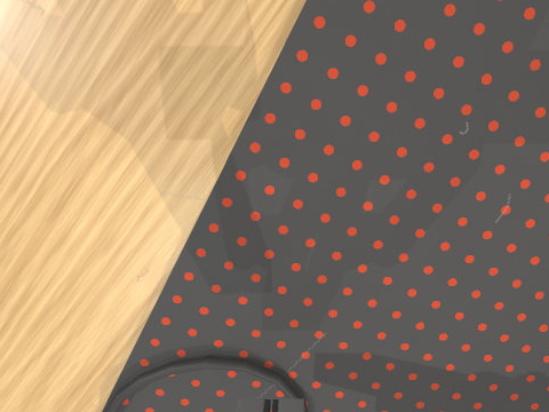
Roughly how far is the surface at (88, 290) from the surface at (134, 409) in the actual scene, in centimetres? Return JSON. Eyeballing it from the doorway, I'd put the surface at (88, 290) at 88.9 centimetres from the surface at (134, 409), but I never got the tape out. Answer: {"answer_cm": 4.9}
